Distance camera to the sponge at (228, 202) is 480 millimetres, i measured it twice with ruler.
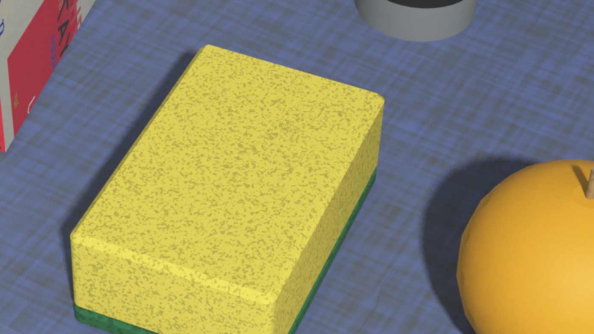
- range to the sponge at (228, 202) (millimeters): 480
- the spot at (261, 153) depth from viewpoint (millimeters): 496
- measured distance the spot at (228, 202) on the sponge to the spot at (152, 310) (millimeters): 37
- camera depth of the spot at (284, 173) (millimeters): 490
